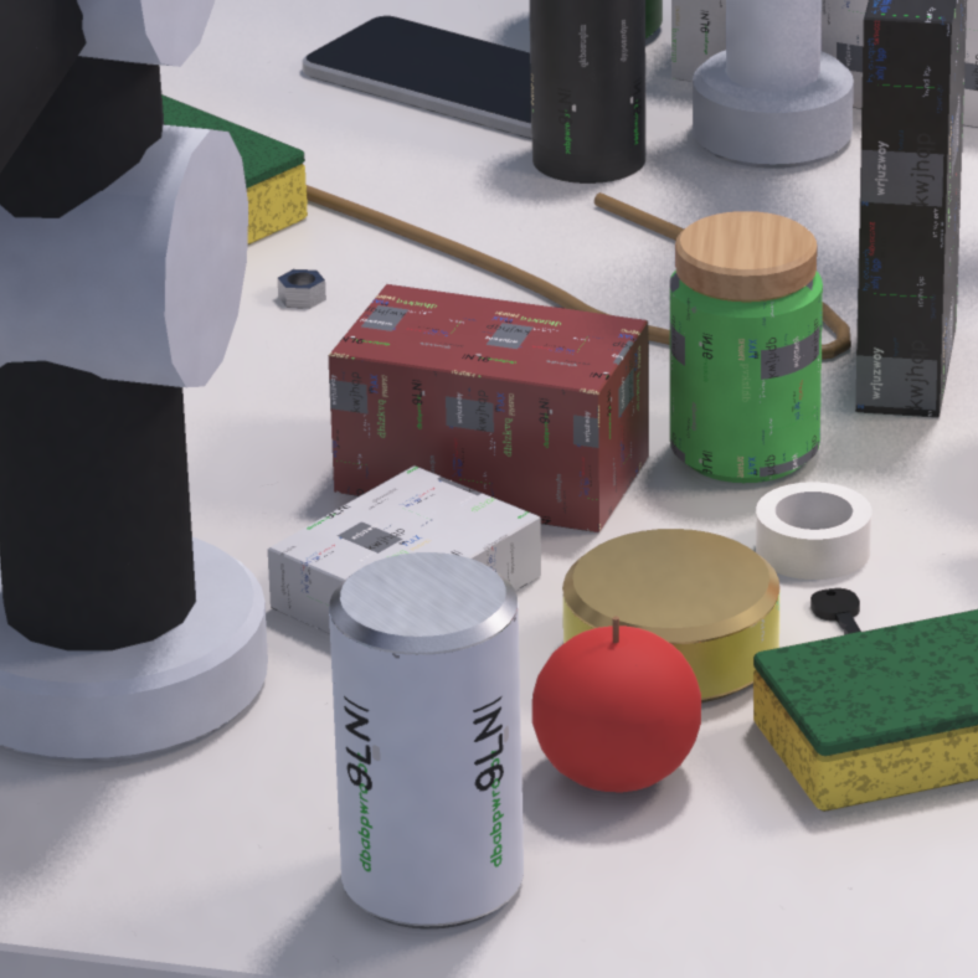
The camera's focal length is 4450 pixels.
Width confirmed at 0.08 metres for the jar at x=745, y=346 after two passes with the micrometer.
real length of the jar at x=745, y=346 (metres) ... 0.14
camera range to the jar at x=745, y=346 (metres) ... 2.33
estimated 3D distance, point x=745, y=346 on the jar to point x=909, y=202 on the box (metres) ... 0.13
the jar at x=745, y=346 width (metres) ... 0.08
